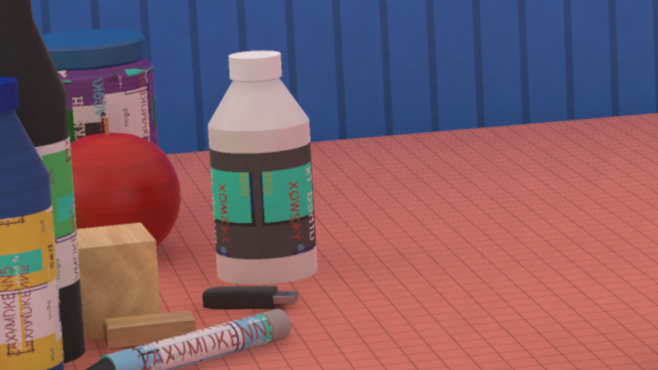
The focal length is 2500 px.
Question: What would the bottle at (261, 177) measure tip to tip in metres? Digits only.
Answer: 0.13

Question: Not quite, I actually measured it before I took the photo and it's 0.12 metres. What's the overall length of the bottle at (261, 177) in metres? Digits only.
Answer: 0.12

